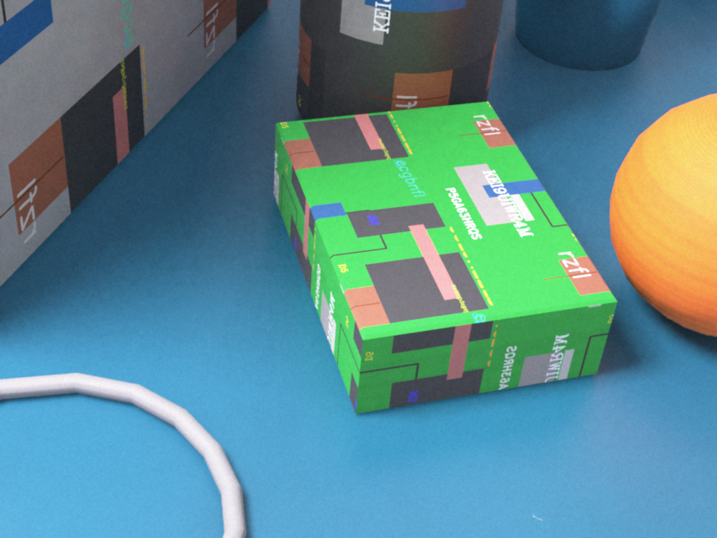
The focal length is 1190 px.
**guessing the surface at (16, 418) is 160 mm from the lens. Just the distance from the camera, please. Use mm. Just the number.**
289

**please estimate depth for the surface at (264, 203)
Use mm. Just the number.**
359

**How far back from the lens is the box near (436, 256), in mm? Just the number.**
303

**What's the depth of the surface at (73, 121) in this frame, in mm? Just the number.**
334

